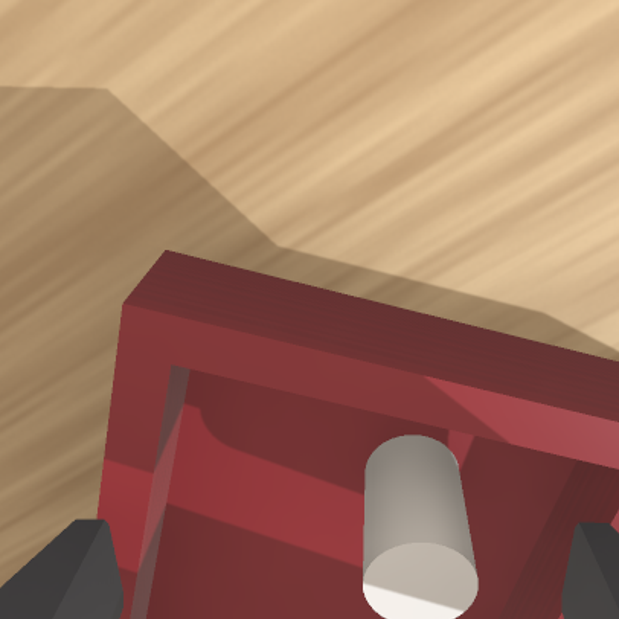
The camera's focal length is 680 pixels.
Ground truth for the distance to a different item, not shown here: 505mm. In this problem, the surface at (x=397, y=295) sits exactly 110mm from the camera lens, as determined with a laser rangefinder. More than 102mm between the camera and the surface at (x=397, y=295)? yep
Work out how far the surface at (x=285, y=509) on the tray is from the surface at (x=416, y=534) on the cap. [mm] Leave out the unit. 37
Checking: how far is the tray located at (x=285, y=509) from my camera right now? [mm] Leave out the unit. 127
